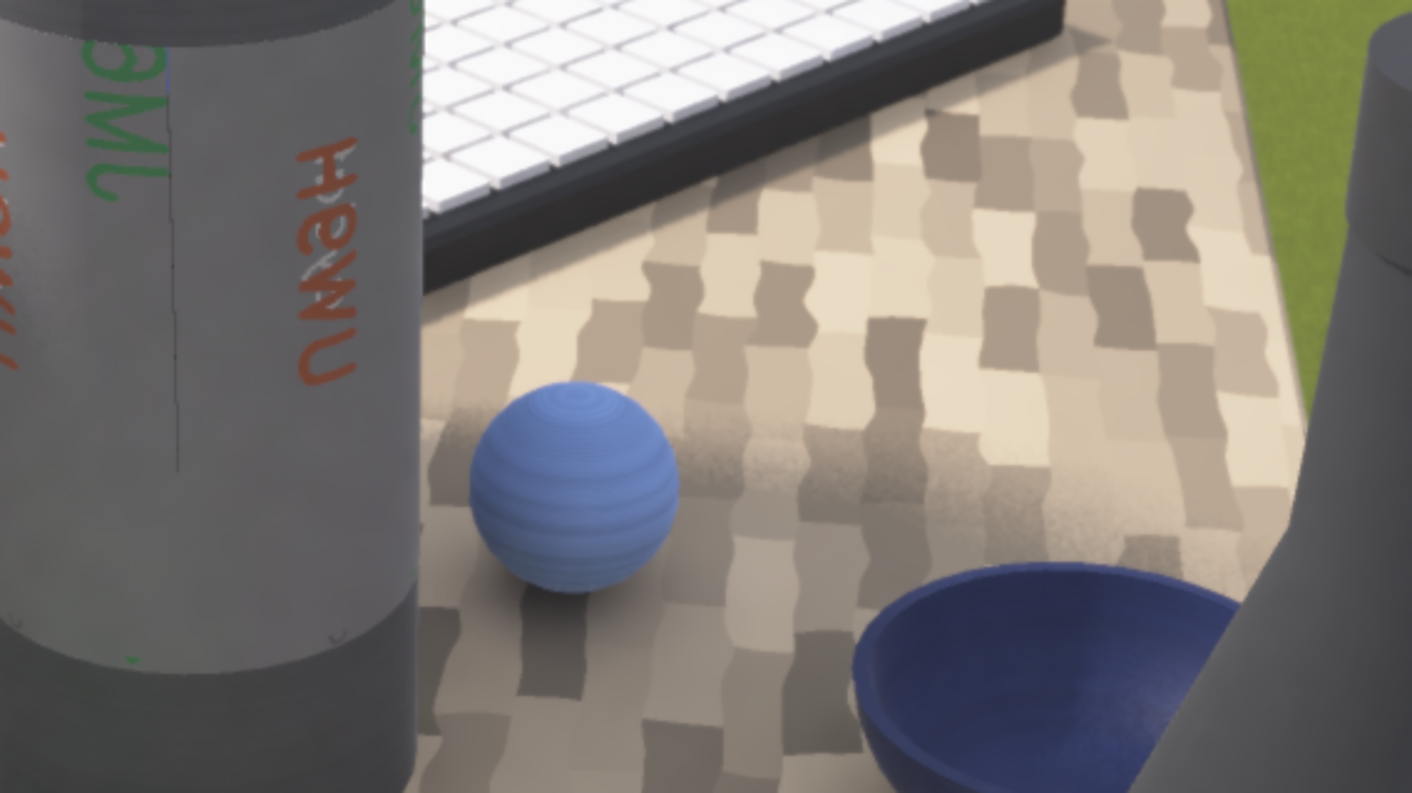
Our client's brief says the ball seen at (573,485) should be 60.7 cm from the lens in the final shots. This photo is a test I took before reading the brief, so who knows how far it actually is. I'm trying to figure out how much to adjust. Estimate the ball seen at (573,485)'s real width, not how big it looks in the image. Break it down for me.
Depth ≈ 69.2 cm
Edges: (471, 485), (677, 485)
Apparent size = 677 − 471 = 206 px
Focal length ≈ 3680 px
True size = depth × apparent size / focal length = 69.2 × 206 / 3680 = 3.9 cm
